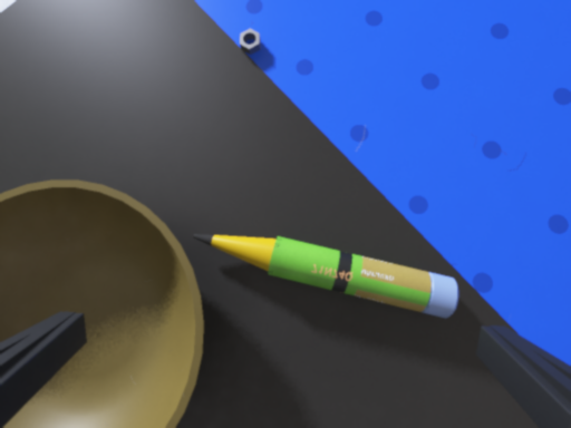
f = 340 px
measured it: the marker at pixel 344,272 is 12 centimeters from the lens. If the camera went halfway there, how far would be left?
6 centimeters
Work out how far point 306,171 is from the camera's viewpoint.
14.2 centimeters
